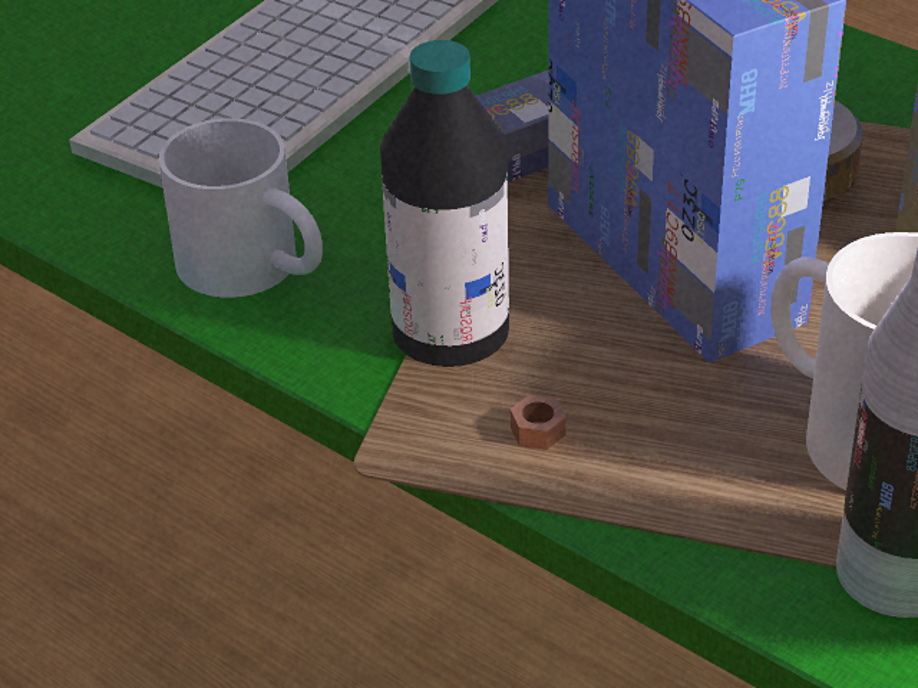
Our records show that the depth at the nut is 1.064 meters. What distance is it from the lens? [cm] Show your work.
Distance from the camera ≈ 106.4 cm (your figure)
So the depth is 106.4 cm.
